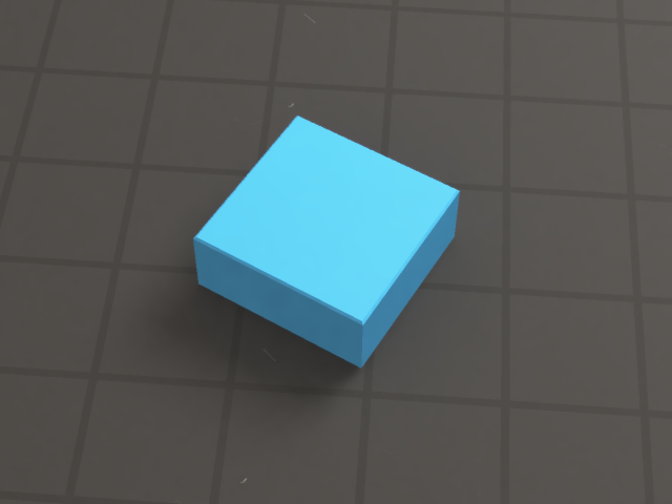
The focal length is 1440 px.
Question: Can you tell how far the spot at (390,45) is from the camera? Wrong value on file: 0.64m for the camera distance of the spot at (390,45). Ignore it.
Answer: Around 0.562m

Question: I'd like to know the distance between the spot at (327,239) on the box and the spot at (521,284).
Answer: Around 0.072m

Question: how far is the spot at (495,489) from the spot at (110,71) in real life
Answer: Around 0.223m

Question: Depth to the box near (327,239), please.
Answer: Around 0.471m

